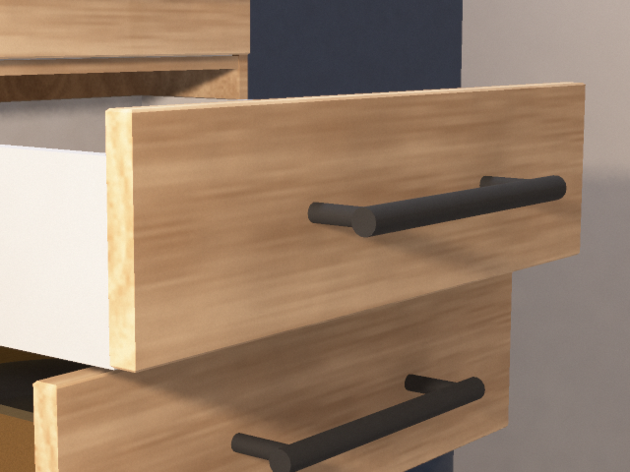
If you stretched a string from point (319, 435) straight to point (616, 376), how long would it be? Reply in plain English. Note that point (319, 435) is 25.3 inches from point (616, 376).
Straight line: 25.3 inches.
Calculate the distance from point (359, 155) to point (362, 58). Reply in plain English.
It comes to 198.2 inches.
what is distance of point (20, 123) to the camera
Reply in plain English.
30.9 inches from the camera.
